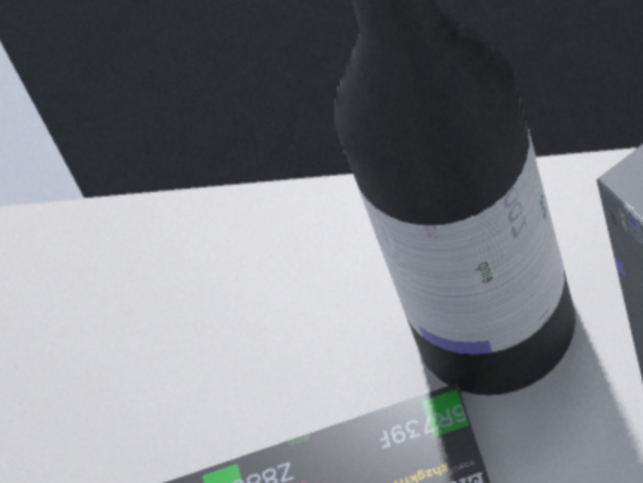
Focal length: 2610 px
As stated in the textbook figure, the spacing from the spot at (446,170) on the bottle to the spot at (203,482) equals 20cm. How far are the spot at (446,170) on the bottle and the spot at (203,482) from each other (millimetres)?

You said it's 200 mm.

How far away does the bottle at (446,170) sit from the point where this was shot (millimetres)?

Depth: 899 mm.

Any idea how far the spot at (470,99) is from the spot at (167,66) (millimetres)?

I get 454 mm.

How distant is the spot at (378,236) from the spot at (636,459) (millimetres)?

I get 139 mm.

